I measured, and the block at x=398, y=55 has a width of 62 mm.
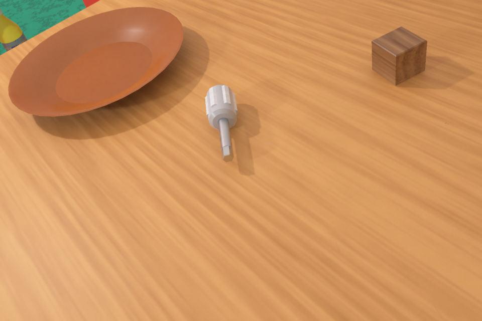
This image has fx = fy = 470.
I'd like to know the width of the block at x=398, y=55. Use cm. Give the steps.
Real size ~ 6.2 cm (given)
There's nothing to calculate: the width is 6.2 cm.
